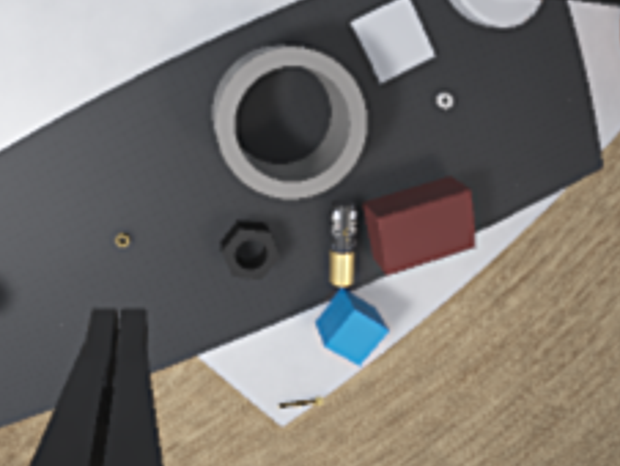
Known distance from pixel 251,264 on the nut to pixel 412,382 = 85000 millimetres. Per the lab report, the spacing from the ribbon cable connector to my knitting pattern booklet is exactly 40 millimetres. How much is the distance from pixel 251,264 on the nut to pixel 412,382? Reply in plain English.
About 1031 millimetres, going by the photo. Is 85000 millimetres a typo?
